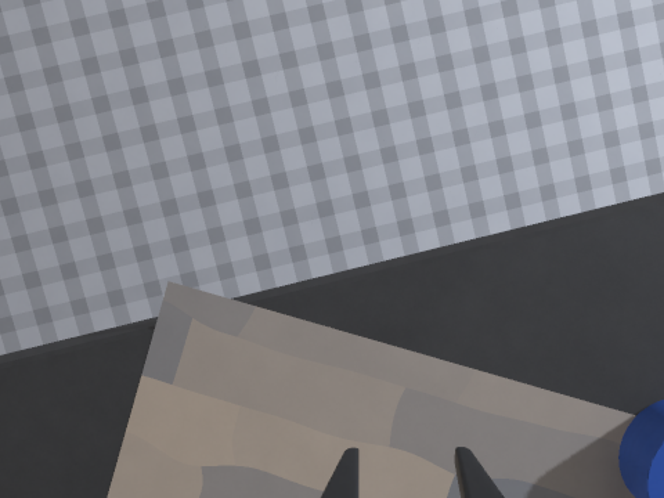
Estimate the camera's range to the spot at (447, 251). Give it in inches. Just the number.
11.4

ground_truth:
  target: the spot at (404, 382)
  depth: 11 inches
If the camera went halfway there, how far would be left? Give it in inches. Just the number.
5.5

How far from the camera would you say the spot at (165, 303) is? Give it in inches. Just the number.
10.8

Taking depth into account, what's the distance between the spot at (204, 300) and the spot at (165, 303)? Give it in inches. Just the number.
0.6

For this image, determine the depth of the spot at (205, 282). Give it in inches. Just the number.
40.8

